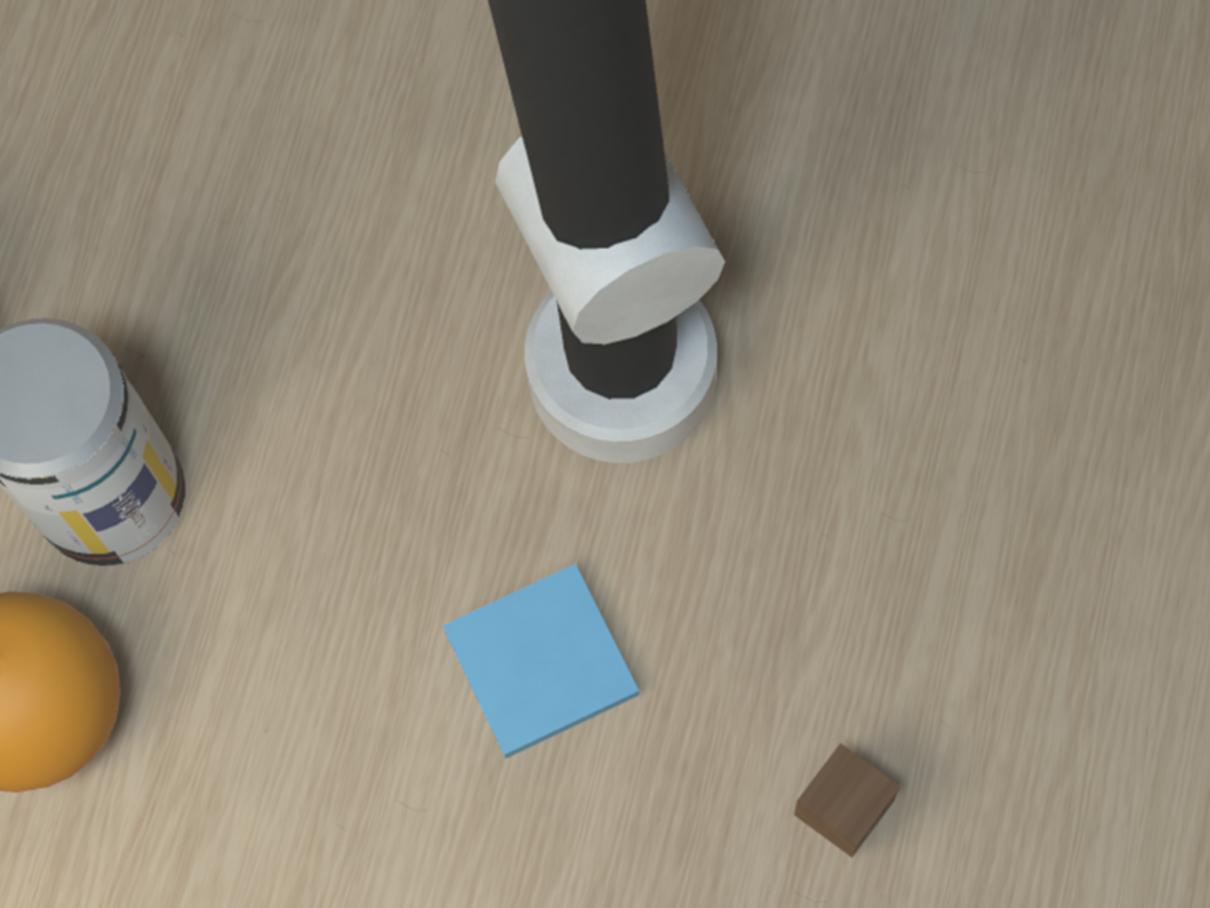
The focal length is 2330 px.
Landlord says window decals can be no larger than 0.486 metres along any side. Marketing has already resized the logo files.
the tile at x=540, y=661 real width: 0.062 metres
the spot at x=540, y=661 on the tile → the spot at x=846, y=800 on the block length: 0.144 metres
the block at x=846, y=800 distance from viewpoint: 0.948 metres
